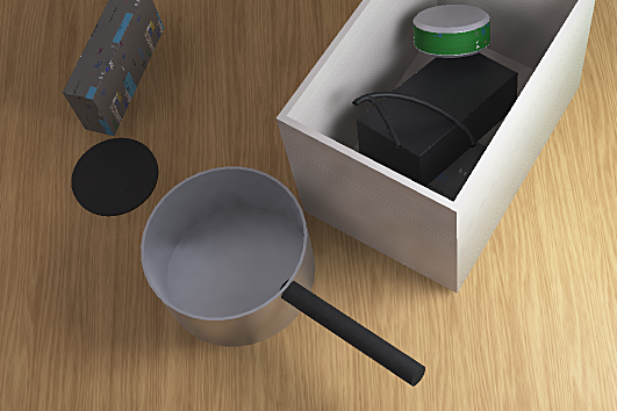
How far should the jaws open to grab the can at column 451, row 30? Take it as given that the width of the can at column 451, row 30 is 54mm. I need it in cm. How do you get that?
Physical size = 5.4 cm (your figure)
So the width is 5.4 cm.
